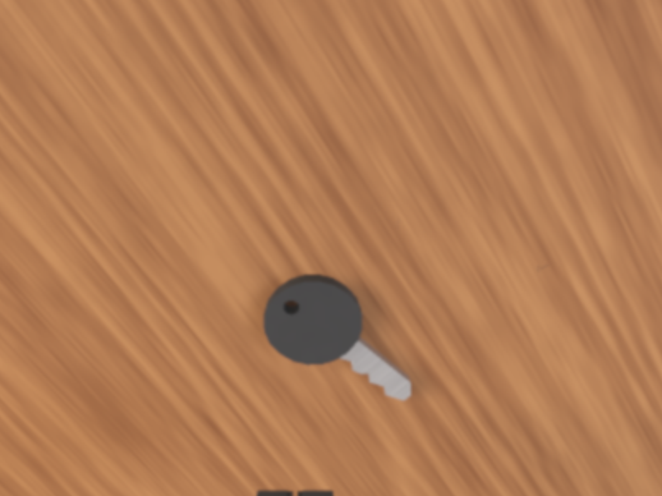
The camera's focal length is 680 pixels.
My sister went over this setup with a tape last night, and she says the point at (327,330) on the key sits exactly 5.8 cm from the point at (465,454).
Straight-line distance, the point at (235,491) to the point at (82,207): 9.4 cm.
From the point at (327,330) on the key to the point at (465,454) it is 5.8 cm.
